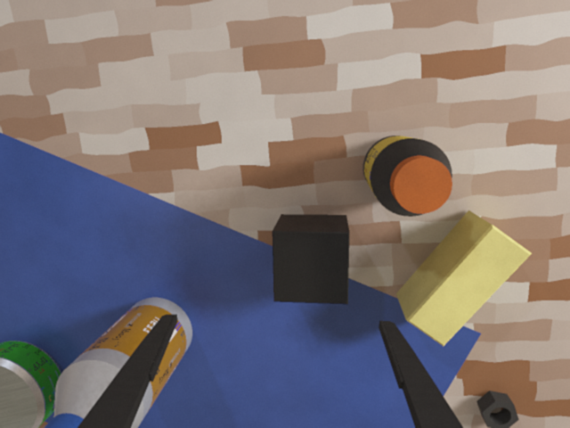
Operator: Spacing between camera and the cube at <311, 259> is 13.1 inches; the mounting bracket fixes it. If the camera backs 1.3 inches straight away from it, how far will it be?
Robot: 14.4 inches.
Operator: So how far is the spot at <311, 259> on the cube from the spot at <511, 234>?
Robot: 7.9 inches.
